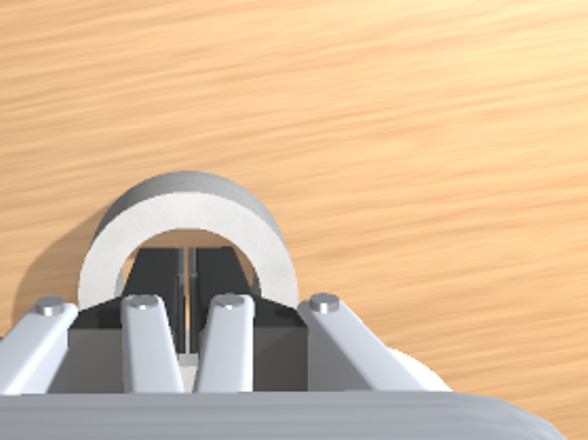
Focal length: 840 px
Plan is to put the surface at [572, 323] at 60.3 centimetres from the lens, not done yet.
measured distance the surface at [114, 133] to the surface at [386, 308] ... 18.5 centimetres
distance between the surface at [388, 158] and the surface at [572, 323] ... 14.5 centimetres
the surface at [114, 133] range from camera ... 45.1 centimetres
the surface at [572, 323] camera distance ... 51.5 centimetres
